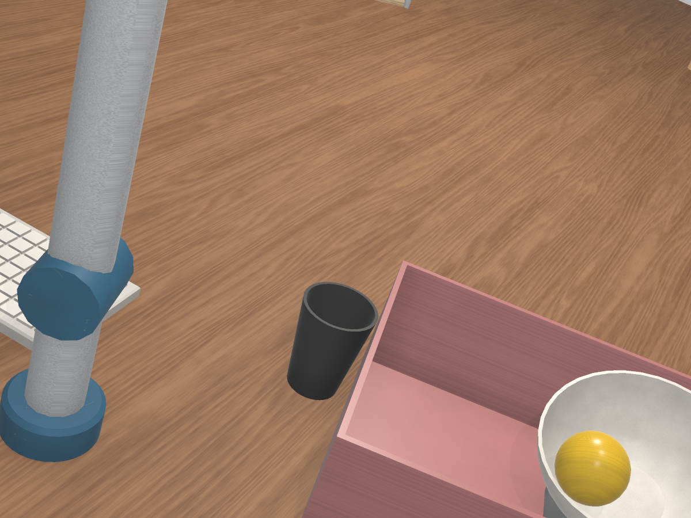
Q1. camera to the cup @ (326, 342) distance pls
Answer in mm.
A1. approx. 812 mm

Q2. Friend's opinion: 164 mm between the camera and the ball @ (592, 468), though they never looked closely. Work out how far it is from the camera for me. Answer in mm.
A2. approx. 694 mm

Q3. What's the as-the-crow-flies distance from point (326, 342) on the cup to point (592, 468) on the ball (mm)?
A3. approx. 246 mm

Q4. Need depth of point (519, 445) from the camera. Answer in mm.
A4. approx. 889 mm

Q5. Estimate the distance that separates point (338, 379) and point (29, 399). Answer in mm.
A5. approx. 275 mm

